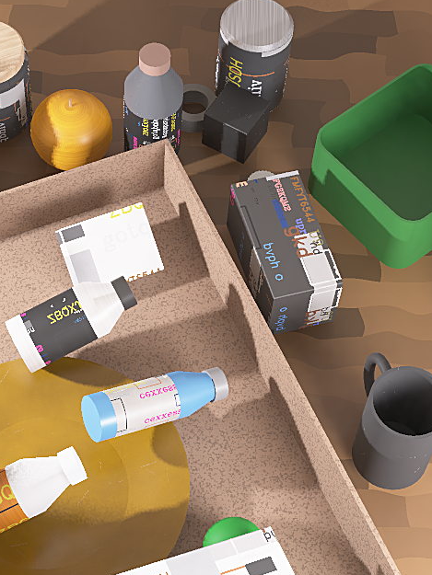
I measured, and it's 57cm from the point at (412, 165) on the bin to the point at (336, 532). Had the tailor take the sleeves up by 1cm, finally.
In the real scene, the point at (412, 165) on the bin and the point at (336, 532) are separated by 57cm, point to point.
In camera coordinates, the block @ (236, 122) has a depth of 191cm.
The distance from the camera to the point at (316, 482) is 171cm.
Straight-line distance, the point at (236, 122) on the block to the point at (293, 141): 11cm.
